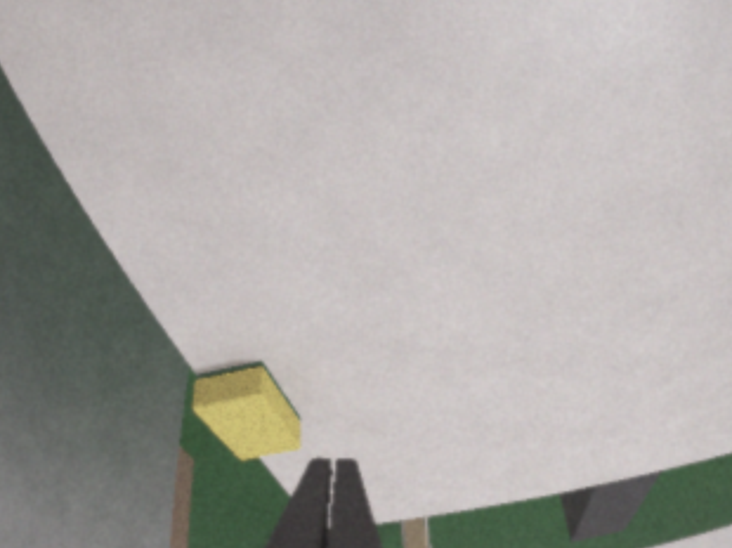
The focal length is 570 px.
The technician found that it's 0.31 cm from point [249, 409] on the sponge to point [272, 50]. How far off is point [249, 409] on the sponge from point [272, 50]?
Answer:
Roughly 0.31m. The 0.31 cm figure must have the wrong number or unit.
